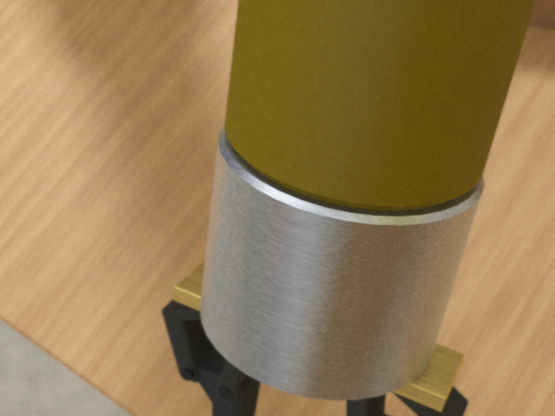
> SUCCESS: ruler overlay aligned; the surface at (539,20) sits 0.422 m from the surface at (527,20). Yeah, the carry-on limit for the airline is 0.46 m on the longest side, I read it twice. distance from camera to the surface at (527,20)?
about 0.253 m
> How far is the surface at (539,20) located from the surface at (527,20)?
0.422 m
